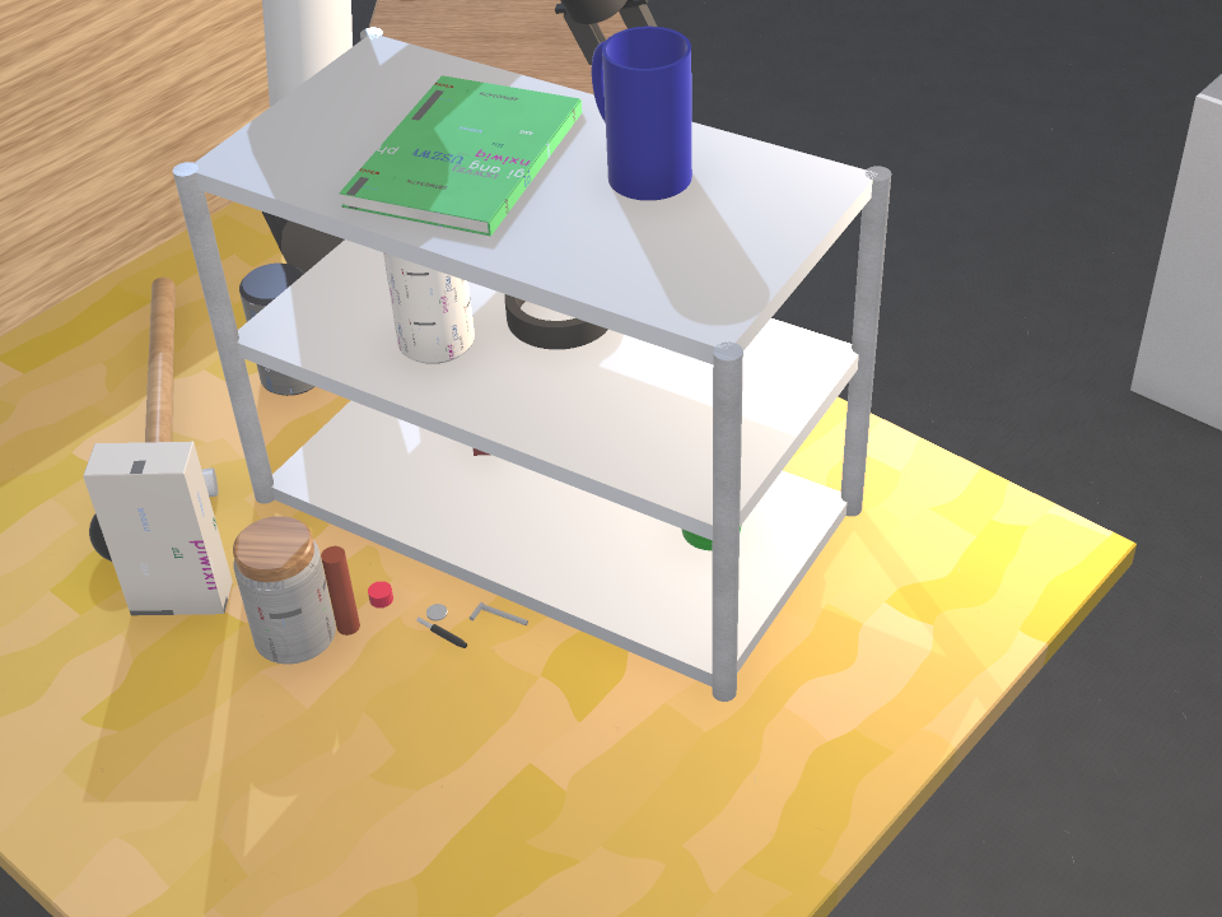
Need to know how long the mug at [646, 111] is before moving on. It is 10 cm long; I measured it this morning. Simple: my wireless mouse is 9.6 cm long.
10 cm

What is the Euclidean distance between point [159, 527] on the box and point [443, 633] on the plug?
around 20 cm

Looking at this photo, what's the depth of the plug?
around 113 cm

